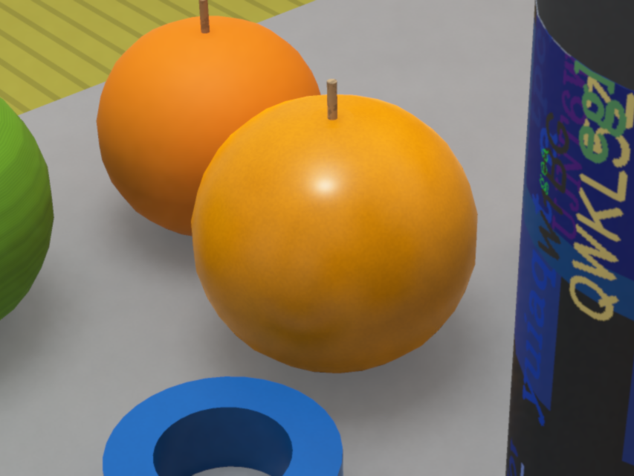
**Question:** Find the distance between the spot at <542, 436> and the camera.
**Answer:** 272 mm

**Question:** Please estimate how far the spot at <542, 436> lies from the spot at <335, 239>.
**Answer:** 105 mm

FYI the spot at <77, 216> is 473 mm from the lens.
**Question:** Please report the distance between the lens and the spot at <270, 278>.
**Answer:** 370 mm

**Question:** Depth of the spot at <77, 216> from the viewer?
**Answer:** 473 mm

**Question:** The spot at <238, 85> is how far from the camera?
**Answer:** 425 mm

